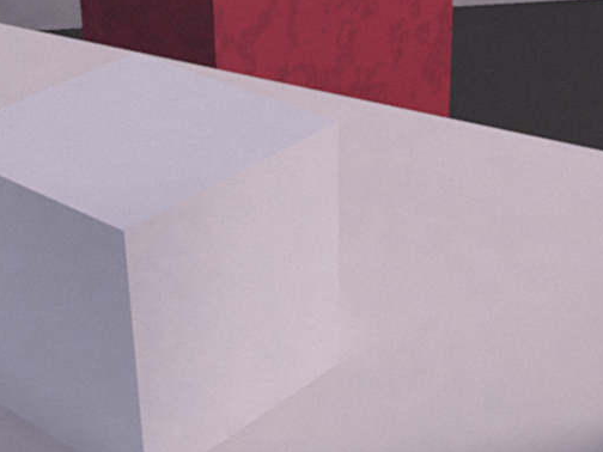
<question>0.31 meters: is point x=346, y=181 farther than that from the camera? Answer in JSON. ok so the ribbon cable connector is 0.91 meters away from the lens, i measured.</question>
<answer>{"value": true}</answer>
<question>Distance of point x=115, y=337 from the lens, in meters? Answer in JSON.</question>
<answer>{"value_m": 0.26}</answer>
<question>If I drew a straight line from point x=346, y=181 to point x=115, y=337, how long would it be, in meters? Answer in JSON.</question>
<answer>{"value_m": 0.13}</answer>
